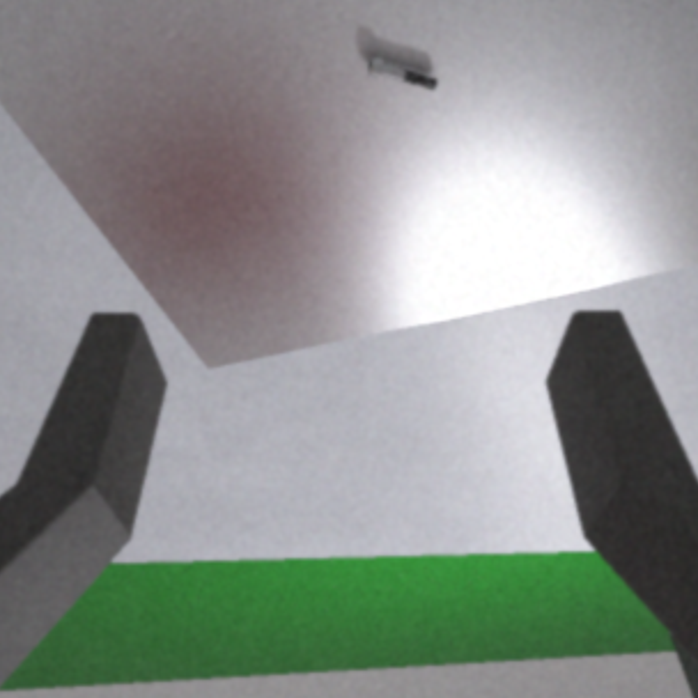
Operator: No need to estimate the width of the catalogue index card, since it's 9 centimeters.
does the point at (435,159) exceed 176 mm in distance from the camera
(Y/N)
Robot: Y.
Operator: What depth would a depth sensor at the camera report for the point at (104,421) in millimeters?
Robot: Around 87 mm.
